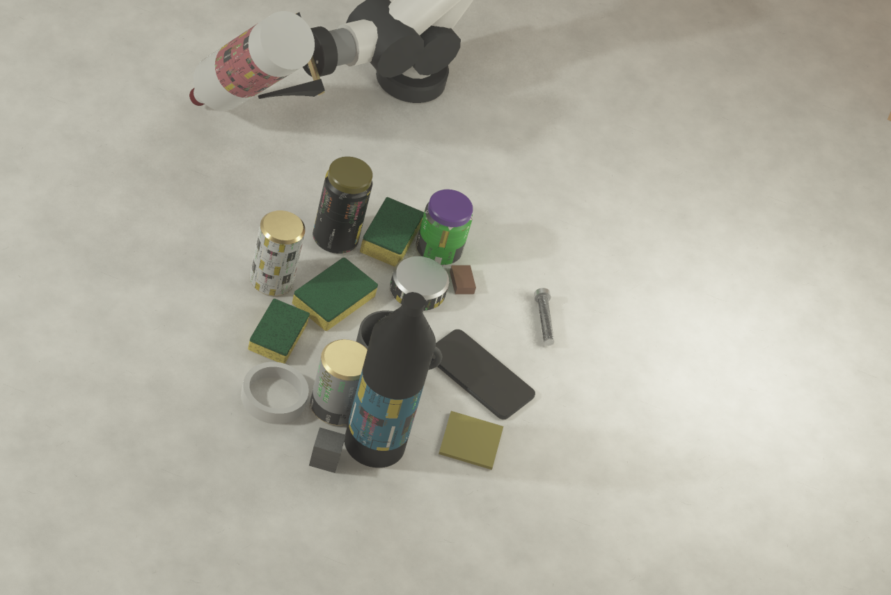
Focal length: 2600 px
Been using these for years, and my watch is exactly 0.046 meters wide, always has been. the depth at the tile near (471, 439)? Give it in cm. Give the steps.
Physical span ≈ 7.8 cm
Edge pixels: (445, 432), (497, 447)
Span in the image = √((497 - 445)² + (447 - 432)²) = 54 px
Depth = focal length × physical span / span in the image = 2600 × 7.8 / 54 = 375.6 cm
